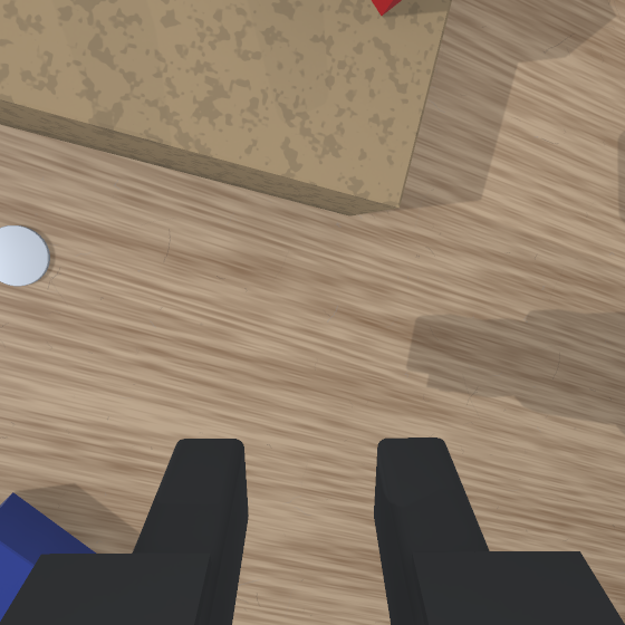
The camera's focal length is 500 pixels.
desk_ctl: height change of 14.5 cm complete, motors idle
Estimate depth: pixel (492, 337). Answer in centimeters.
20.2 centimeters.

